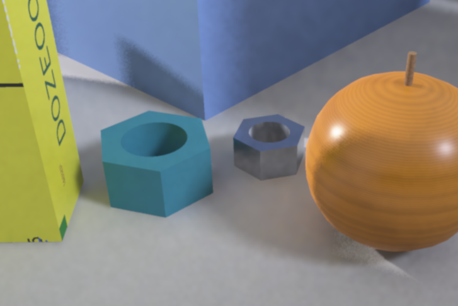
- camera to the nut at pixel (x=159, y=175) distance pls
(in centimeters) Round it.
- approximately 22 cm
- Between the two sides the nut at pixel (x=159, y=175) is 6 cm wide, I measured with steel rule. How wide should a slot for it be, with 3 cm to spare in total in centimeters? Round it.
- 9 cm
